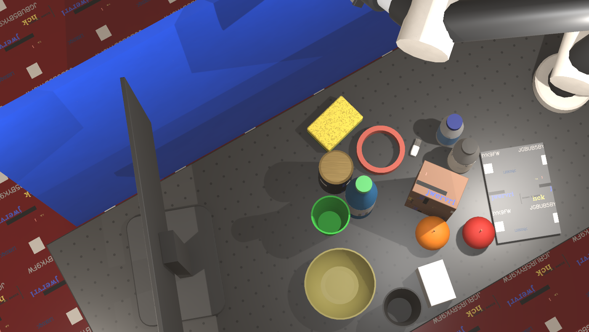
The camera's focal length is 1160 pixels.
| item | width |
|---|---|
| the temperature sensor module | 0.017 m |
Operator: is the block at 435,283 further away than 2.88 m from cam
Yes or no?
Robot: No
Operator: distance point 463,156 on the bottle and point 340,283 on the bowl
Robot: 0.35 m
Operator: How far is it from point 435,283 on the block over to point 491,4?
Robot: 0.61 m
